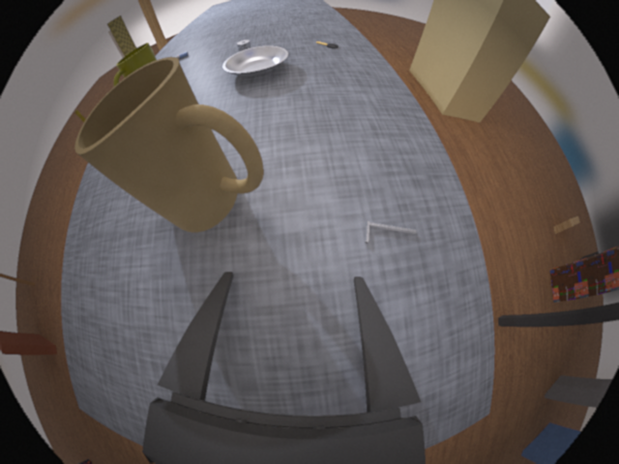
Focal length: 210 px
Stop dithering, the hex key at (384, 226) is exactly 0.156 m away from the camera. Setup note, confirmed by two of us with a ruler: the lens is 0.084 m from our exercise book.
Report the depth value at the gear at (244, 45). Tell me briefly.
The camera sees the gear at (244, 45) at a depth of 0.249 m.
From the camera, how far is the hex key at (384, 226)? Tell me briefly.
Relative to the camera, the hex key at (384, 226) sits at a depth of 0.156 m.
